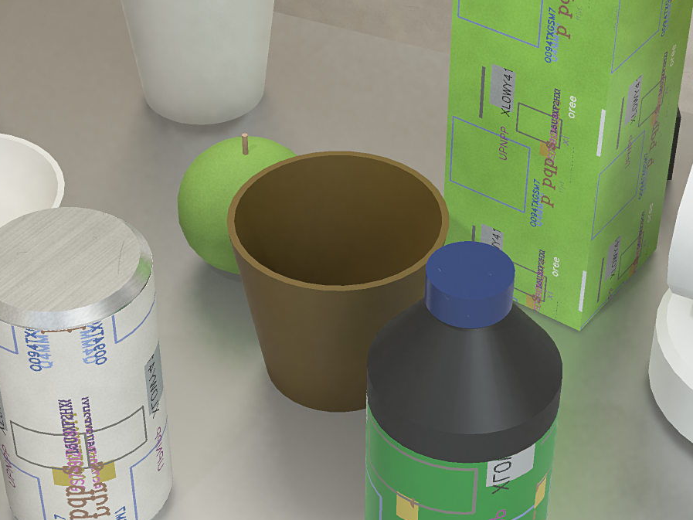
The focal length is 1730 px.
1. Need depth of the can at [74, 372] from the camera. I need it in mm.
610 millimetres
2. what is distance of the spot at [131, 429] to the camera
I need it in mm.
641 millimetres
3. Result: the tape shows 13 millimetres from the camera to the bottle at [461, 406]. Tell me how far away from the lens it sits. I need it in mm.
About 582 millimetres, going by the photo. Is 13 millimetres a typo?
